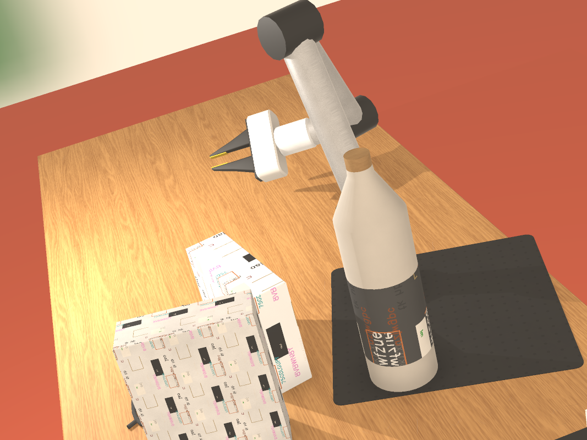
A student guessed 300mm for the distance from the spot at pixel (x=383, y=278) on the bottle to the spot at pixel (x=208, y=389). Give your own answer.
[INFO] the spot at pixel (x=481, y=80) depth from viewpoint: 4100mm
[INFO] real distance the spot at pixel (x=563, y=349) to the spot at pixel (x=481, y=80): 3081mm
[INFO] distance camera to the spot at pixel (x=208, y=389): 1062mm
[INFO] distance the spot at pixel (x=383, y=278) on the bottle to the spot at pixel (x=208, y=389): 239mm
